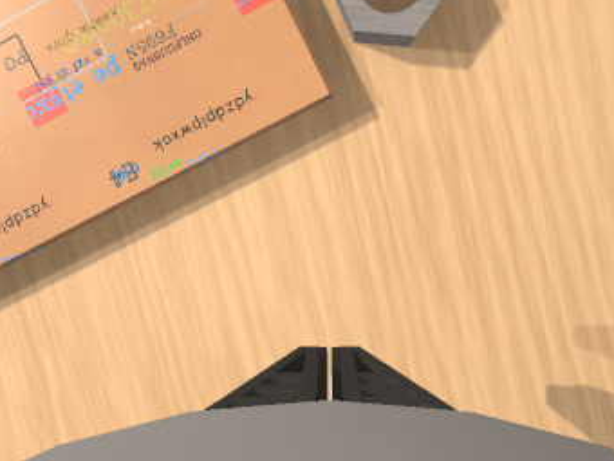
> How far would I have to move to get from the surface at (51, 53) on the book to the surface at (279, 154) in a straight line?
approximately 7.9 cm
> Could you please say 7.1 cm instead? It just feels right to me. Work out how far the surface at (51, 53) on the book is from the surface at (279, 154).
approximately 7.9 cm
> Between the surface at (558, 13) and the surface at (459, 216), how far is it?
approximately 7.2 cm
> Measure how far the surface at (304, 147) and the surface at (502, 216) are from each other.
approximately 7.1 cm
